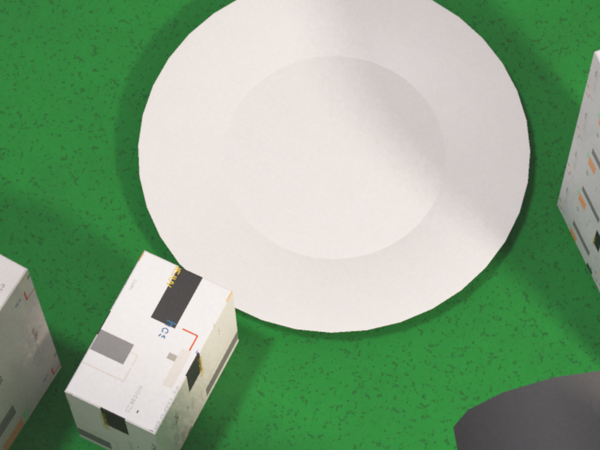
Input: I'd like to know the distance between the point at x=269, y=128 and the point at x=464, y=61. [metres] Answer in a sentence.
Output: The distance is about 0.13m.
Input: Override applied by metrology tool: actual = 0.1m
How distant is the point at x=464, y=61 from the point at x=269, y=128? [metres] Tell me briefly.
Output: Straight line: 0.1m.
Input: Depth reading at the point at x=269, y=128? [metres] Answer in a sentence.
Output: It's 1.06m away.
